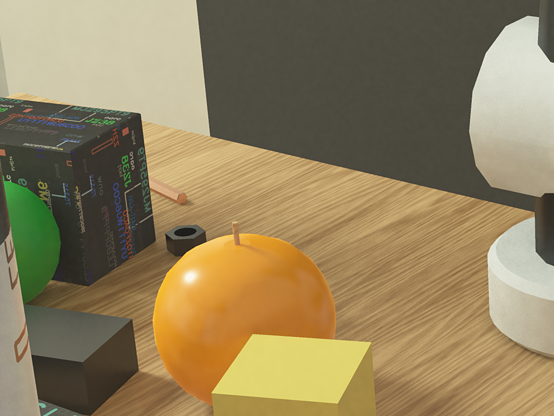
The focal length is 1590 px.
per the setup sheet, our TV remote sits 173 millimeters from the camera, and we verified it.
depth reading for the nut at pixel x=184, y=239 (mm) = 857
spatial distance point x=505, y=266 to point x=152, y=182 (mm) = 288
